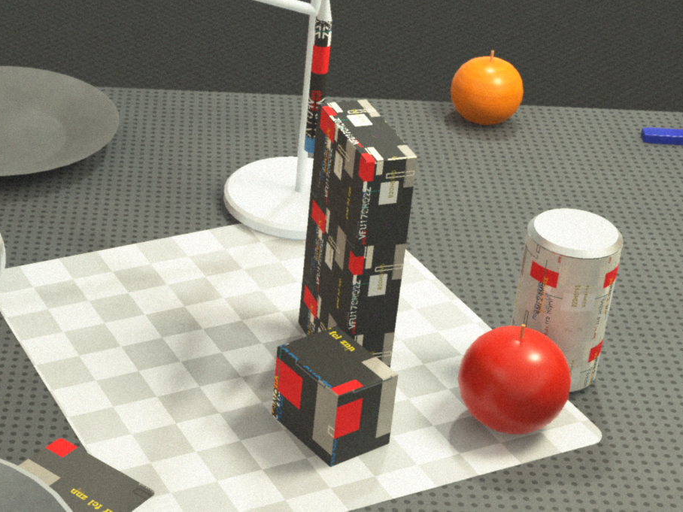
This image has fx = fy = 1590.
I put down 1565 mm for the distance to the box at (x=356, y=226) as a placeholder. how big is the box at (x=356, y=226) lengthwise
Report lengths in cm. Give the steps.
Depth ≈ 111.9 cm
Opposite edges: (349, 334), (370, 105)
Size in pixels = sqrt((370 - 349)^2 + (334 - 105)^2) = 230 px
Real size = depth * size in pixels / focal length = 111.9 * 230 / 1590 = 16.2 cm
